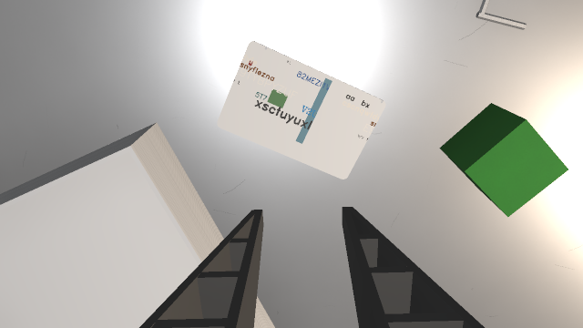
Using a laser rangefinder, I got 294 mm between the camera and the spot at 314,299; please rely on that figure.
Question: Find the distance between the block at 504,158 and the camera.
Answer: 218 mm

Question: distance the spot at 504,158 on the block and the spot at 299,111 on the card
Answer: 112 mm

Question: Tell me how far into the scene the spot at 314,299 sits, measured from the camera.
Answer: 294 mm

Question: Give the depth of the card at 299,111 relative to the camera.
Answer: 246 mm

